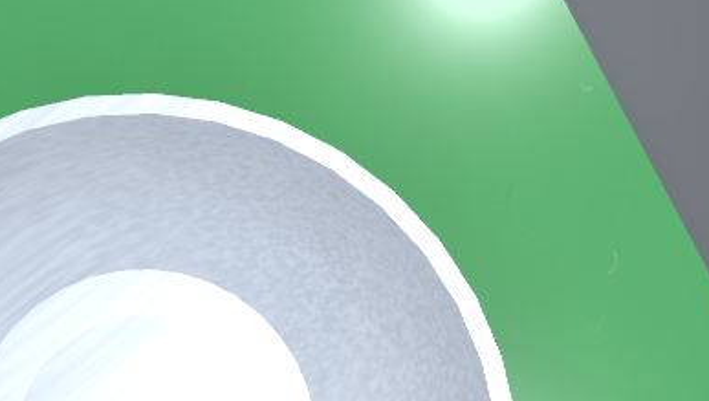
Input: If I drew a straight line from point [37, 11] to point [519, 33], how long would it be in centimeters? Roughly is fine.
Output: Roughly 9 cm.
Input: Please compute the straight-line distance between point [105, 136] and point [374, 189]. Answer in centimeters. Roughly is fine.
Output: About 4 cm, straight-line.
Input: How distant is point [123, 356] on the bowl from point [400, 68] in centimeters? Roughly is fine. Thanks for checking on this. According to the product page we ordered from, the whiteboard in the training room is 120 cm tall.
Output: roughly 7 cm
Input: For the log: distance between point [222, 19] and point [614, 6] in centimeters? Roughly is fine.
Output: 7 cm or so.
